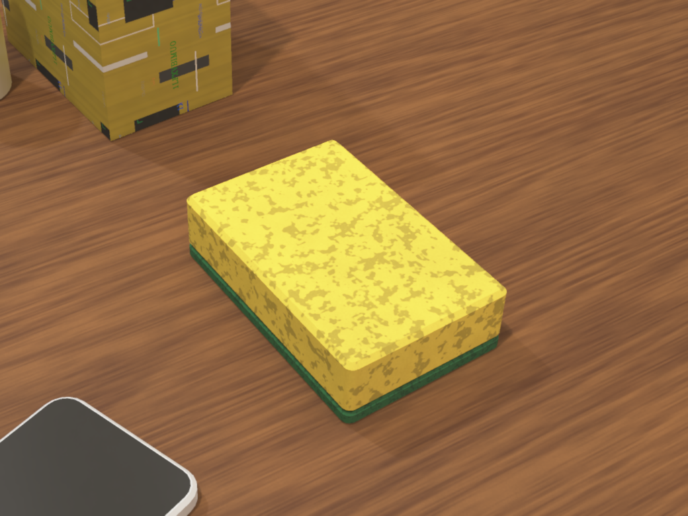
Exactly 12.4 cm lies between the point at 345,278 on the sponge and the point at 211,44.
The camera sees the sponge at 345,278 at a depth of 34 cm.
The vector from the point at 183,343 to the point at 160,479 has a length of 5.3 cm.
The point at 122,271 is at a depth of 37.3 cm.
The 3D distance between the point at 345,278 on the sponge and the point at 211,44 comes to 12.4 cm.
